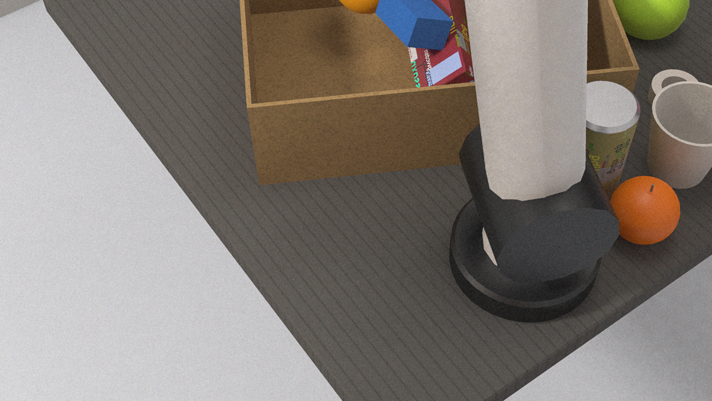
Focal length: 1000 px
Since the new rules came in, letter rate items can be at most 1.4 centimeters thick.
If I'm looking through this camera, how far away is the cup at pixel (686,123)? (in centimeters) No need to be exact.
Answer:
That's 103 centimeters.
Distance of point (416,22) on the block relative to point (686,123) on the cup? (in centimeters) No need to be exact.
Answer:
I'd say 30 centimeters.
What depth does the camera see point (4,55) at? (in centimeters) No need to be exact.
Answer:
I'd say 223 centimeters.
